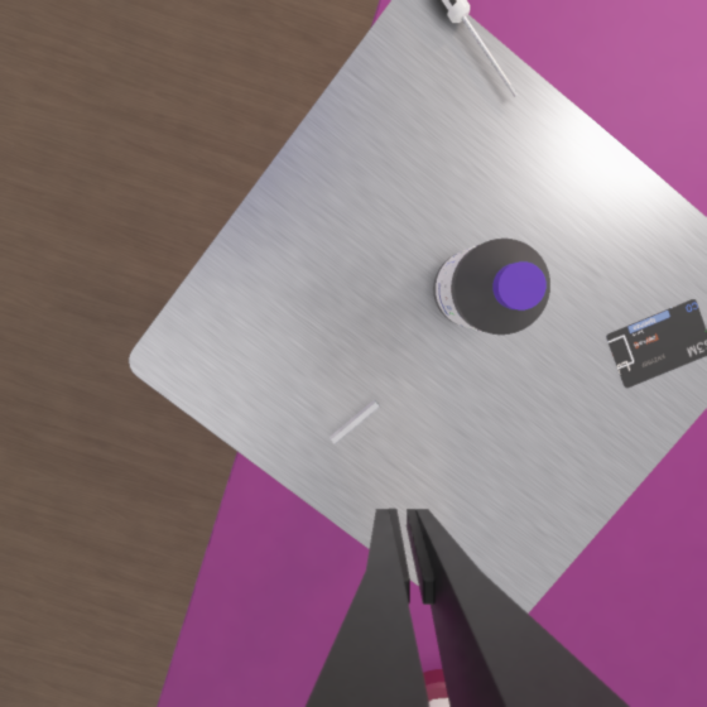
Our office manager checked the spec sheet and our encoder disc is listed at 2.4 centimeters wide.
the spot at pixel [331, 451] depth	48.4 centimeters.
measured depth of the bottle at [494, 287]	33.9 centimeters.
